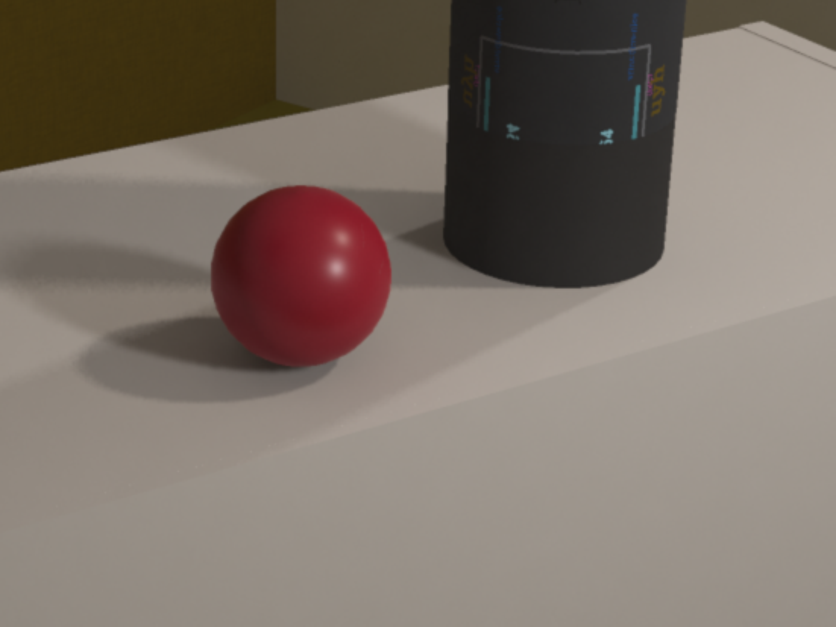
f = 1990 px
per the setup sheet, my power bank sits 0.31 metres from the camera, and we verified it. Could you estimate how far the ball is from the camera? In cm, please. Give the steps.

Real size: about 4.2 cm
Endpoints: (211, 276), (390, 276)
Size in pixels = 390 - 211 = 179 px
Depth = focal length * real size / size in pixels = 1990 * 4.2 / 179 = 46.7 cm
